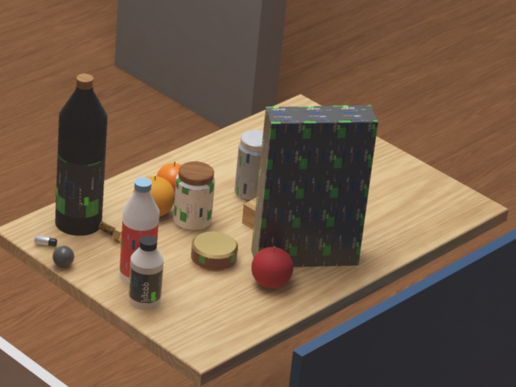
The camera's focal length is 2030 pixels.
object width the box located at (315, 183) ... 20 centimeters
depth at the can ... 368 centimeters
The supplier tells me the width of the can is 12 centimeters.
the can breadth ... 12 centimeters
